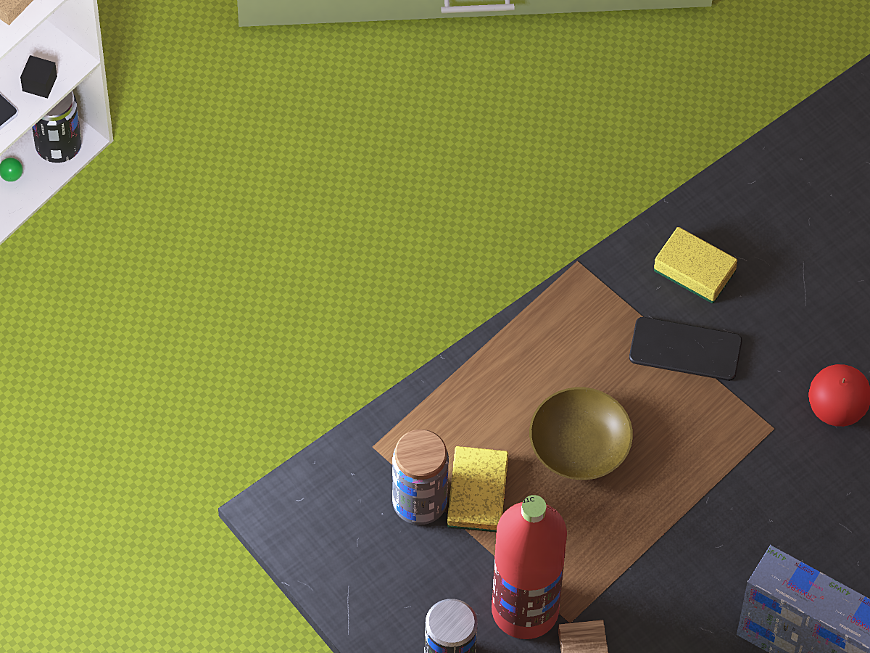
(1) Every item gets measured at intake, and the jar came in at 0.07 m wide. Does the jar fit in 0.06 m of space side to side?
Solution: no
